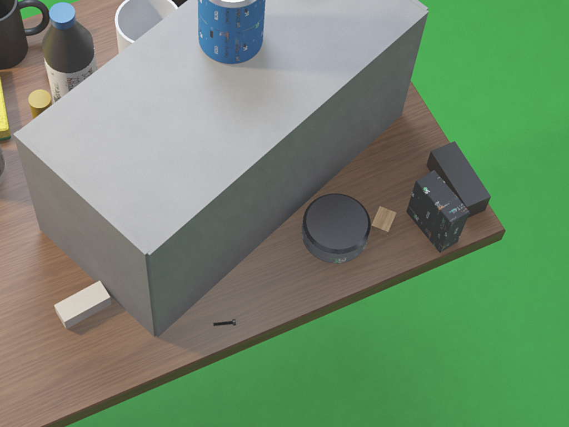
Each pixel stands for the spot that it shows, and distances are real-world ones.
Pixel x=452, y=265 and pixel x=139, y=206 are 132 cm apart.
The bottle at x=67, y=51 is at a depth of 140 cm.
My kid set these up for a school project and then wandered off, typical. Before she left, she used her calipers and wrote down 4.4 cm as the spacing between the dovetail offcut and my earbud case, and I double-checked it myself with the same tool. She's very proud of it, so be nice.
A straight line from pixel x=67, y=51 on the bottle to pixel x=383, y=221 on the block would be 44 cm long.
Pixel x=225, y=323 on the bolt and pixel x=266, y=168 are 22 cm apart.
